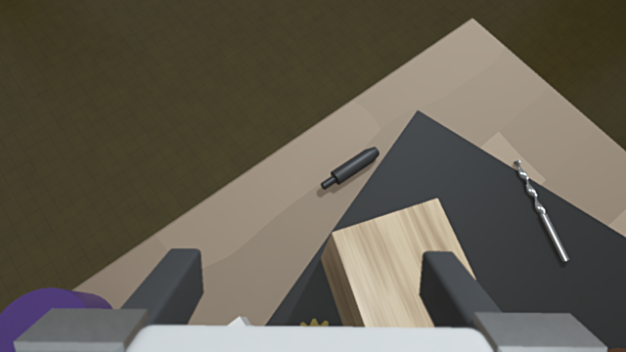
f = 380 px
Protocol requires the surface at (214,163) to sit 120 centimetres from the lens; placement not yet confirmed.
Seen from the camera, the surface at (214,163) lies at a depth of 122.1 centimetres.
